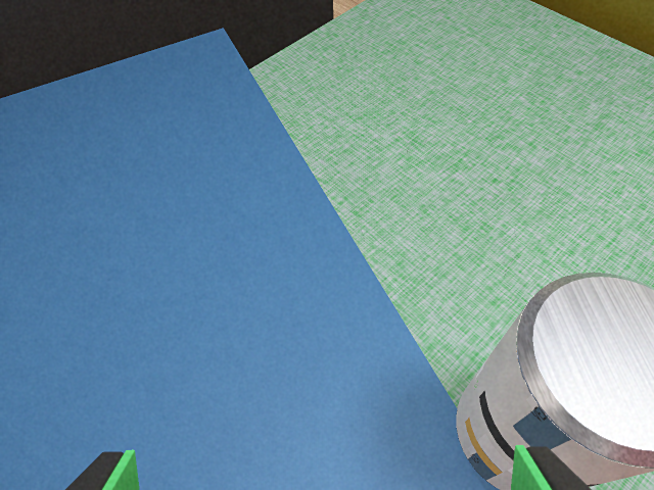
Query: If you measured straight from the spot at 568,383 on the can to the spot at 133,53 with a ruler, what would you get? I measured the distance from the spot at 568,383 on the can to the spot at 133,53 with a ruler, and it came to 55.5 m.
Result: That 55.5 m doesn't fit this picture. I'd estimate 55.5 cm.
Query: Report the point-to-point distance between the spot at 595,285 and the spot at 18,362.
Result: 31.5 cm.
